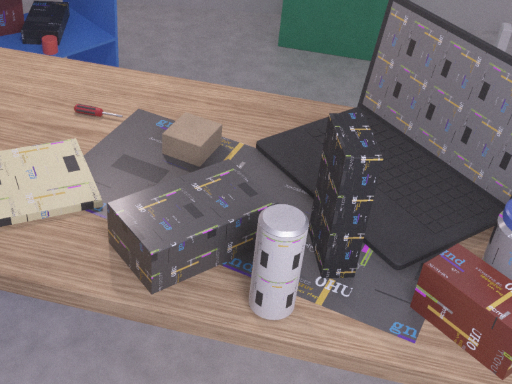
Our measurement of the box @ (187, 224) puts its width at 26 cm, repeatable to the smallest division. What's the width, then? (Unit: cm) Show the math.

True size ≈ 26.0 cm (given)
No estimate is needed, so the answer is 26.0 cm.
